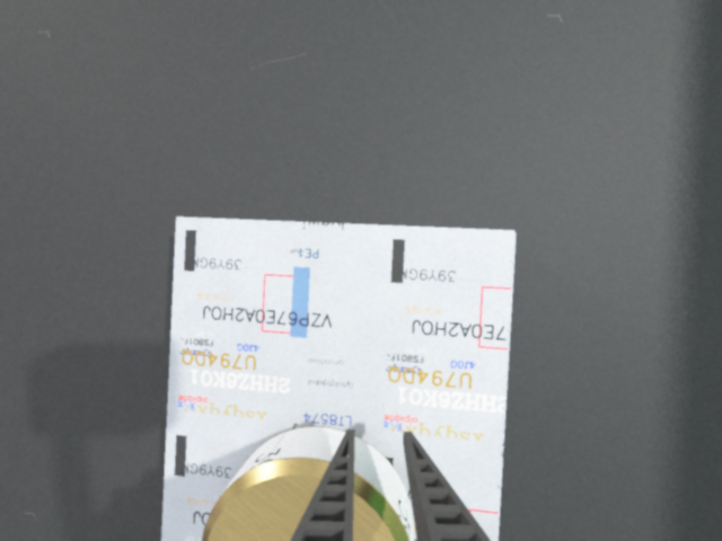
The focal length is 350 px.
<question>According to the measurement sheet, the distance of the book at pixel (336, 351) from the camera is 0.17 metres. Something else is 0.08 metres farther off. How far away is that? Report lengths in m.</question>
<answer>0.25 metres</answer>
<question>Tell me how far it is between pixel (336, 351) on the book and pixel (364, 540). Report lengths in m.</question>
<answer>0.08 metres</answer>
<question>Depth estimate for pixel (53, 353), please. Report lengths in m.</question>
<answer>0.22 metres</answer>
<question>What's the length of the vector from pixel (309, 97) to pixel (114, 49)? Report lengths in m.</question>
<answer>0.13 metres</answer>
